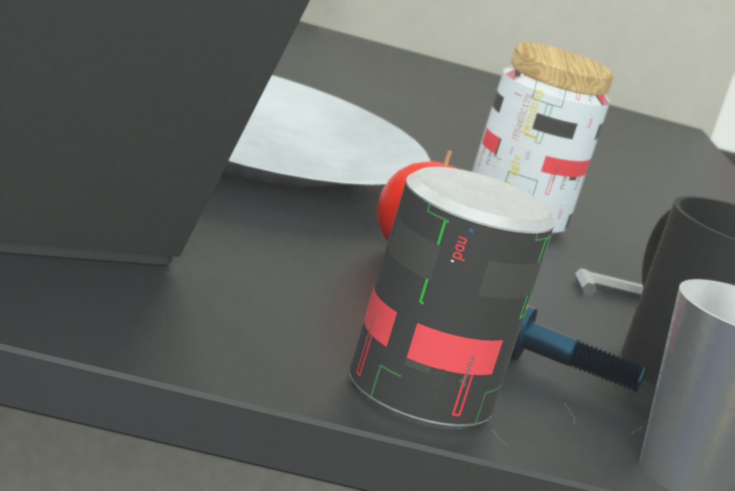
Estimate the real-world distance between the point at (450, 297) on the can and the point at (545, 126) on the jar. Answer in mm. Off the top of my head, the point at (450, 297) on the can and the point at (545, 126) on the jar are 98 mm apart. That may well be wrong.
377 mm
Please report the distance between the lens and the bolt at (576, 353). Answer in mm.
917 mm
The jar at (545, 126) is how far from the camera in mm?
1140 mm
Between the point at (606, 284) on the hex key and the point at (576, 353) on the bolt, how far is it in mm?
187 mm
